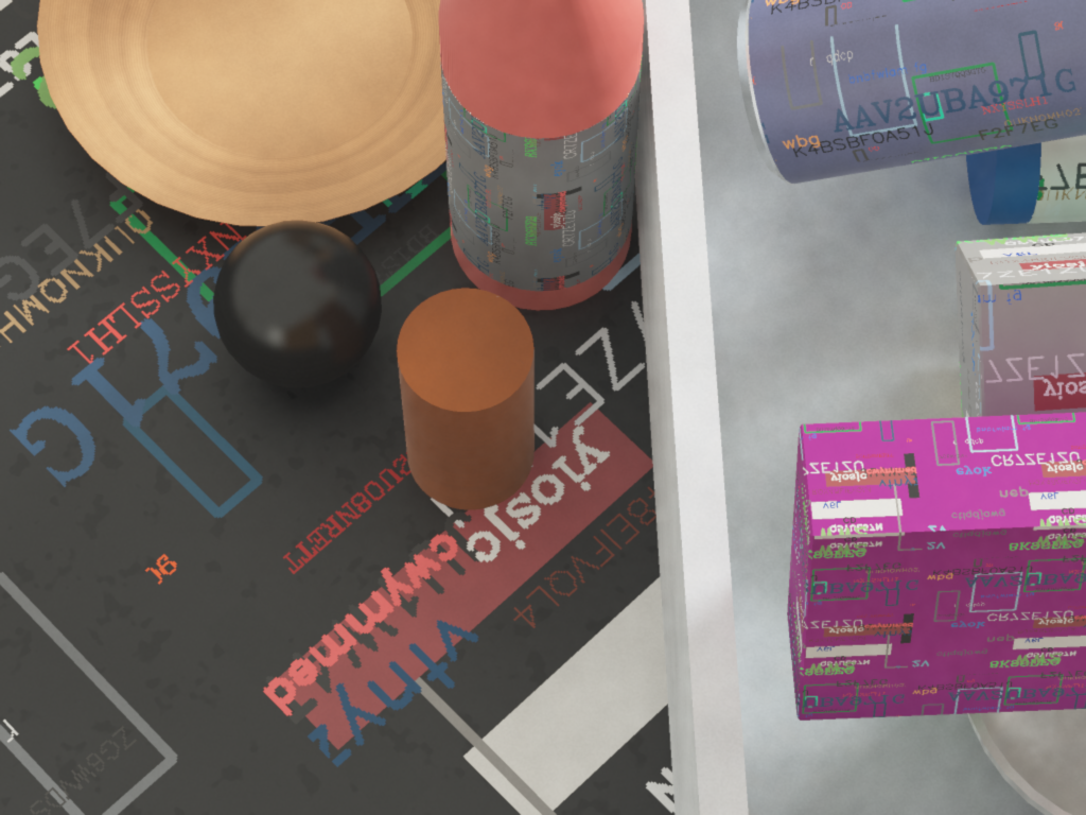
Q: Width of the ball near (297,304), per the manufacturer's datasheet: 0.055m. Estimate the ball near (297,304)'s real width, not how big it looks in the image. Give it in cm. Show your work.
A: Actual span ≈ 5.5 cm (as stated)
So the width is 5.5 cm.
